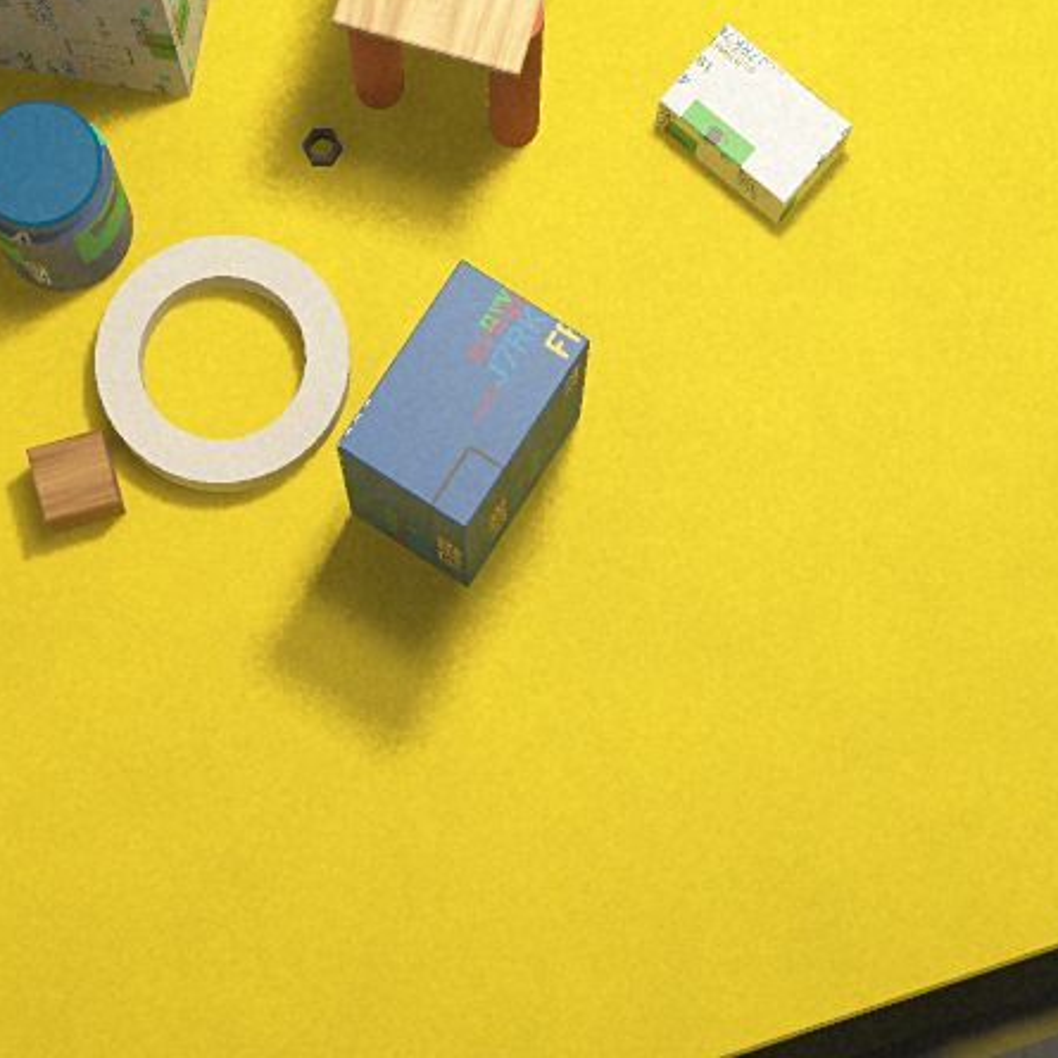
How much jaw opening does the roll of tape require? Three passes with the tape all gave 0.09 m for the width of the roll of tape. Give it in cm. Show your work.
True span = 9.0 cm (from the question)
There's nothing to calculate: the width is 9.0 cm.
